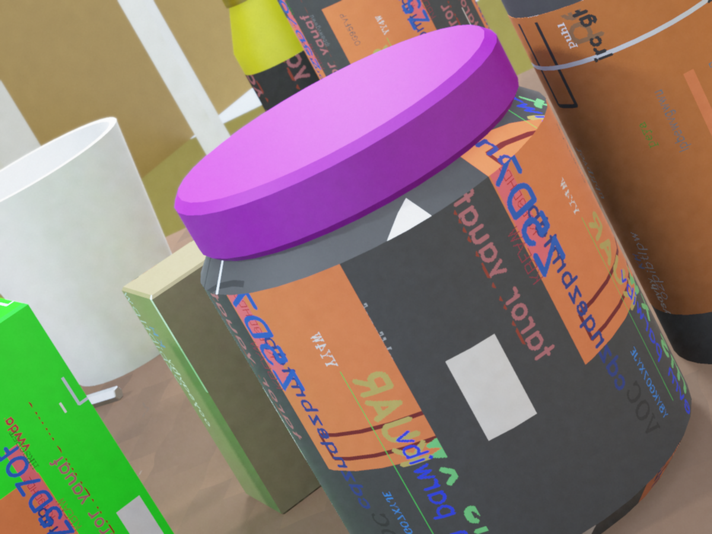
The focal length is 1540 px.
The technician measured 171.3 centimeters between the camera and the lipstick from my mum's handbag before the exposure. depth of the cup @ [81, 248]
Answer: ~59.2 centimeters.
